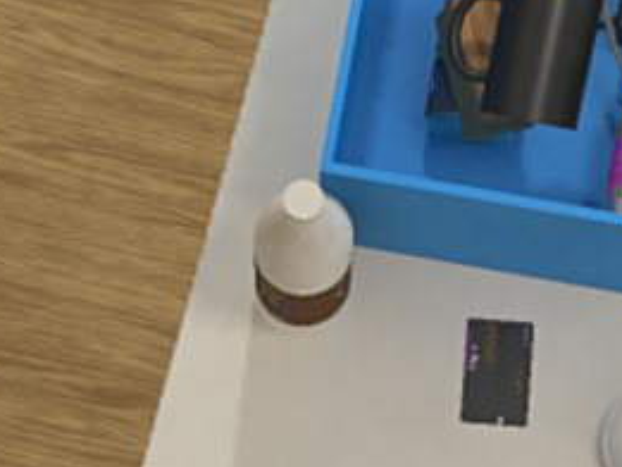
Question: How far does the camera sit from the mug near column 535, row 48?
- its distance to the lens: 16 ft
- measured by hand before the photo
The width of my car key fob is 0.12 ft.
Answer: The depth is 16 ft.

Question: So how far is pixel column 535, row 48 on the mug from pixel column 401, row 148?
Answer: Straight line: 1 ft.

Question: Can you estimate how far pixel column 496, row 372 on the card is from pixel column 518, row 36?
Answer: It comes to 1.2 ft.

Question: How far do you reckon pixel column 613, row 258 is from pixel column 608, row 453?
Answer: It comes to 0.6 ft.

